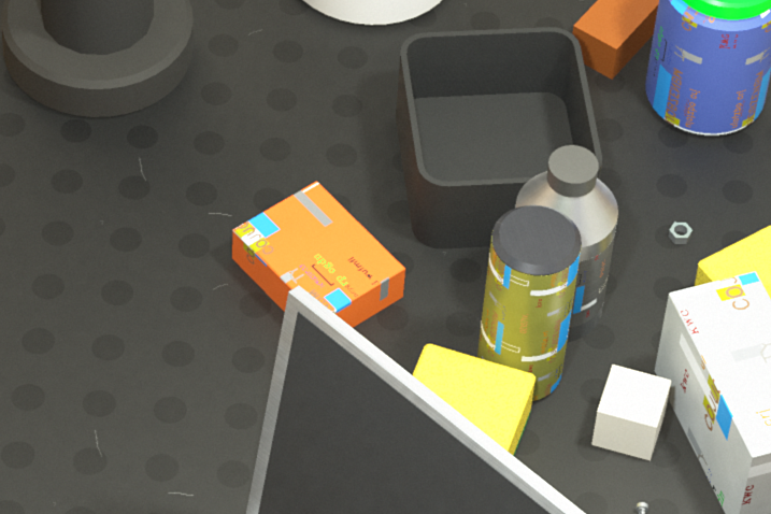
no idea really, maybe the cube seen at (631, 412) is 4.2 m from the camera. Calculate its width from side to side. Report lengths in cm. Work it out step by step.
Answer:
Depth ≈ 199.2 cm
Opposite edges: (600, 404), (661, 420)
Span in the image = √((661 - 600)² + (420 - 404)²) = 63 px
Focal length ≈ 3320 px
True span = depth × span in the image / focal length = 199.2 × 63 / 3320 = 3.8 cm
